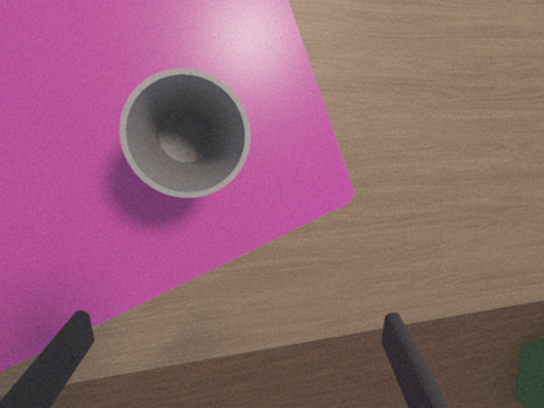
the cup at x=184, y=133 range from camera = 27.5 centimeters.
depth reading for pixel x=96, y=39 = 25.3 centimeters.
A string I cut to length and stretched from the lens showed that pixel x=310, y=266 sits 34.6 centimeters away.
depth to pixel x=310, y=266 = 34.6 centimeters.
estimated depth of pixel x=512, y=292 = 41.7 centimeters.
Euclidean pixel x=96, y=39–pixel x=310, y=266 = 26.6 centimeters.
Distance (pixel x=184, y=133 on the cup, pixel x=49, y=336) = 20.8 centimeters.
